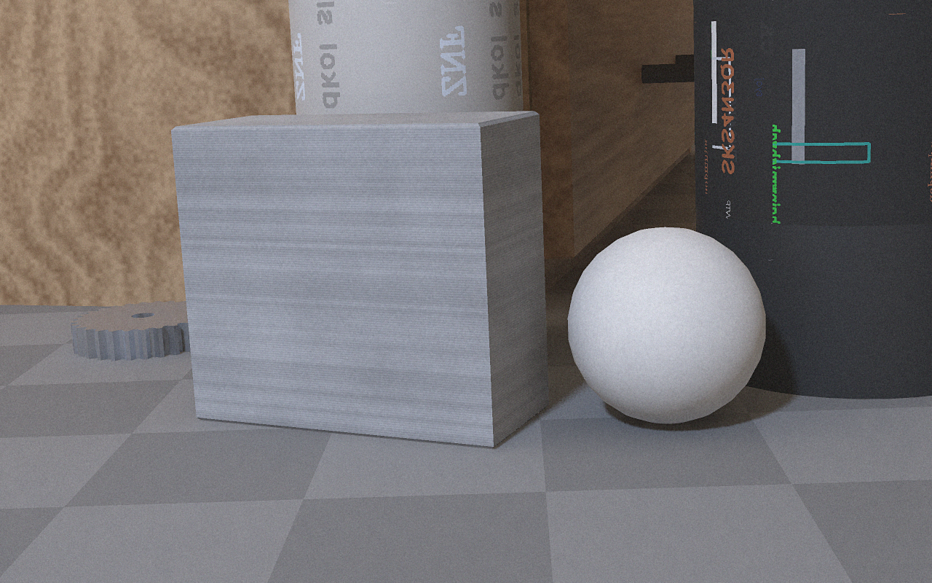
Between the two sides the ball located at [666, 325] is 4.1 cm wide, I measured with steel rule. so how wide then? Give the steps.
True size = 4.1 cm (as stated)
Answer: 4.1 cm
